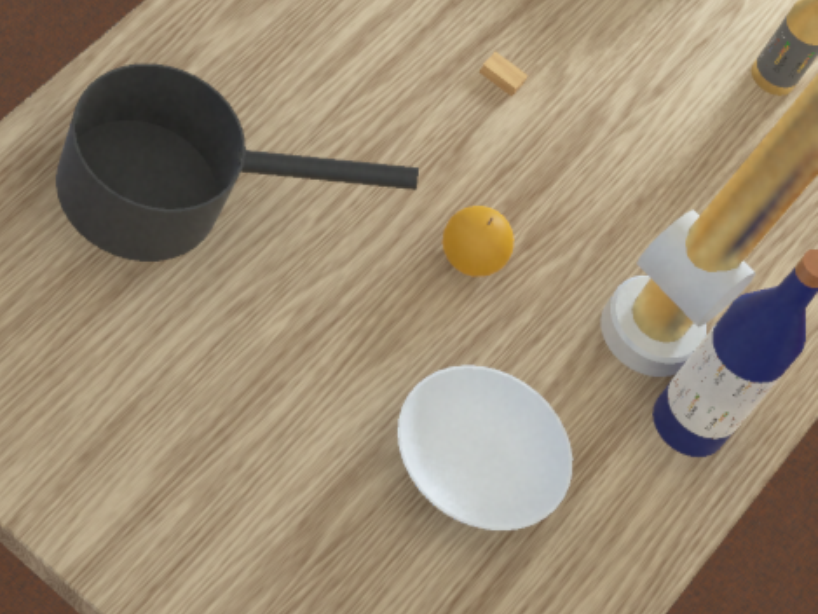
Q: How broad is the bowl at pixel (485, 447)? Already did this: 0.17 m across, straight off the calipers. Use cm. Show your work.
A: True span ~ 17.0 cm (your figure)
Answer: 17.0 cm
